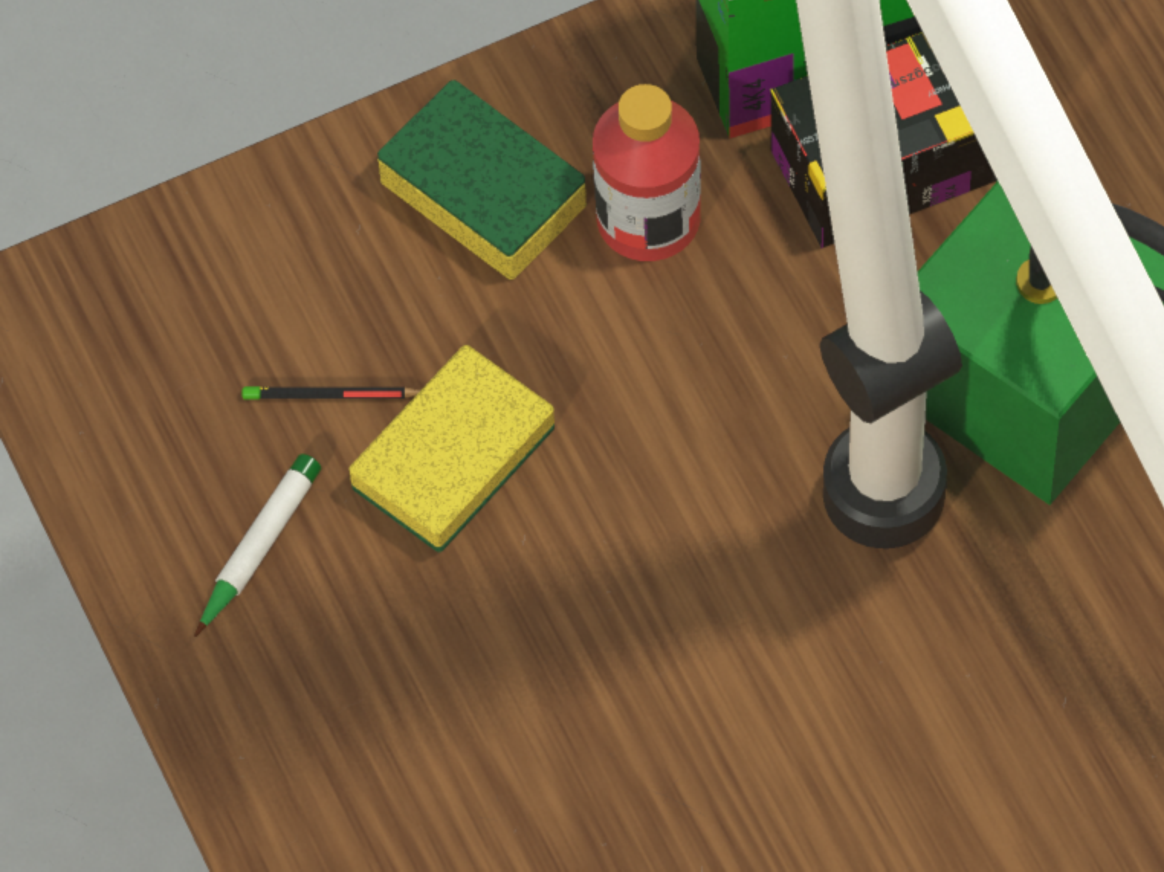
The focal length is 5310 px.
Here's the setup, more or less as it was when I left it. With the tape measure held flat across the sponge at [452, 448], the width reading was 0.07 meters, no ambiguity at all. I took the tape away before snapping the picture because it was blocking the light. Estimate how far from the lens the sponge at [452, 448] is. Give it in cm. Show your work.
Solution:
Actual size ≈ 7.0 cm (from the question)
Endpoints: (407, 406), (498, 489)
Apparent size = √((498 - 407)² + (489 - 406)²) = 123 px
Distance from the camera = focal length × actual size / apparent size = 5310 × 7.0 / 123 = 302.2 cm
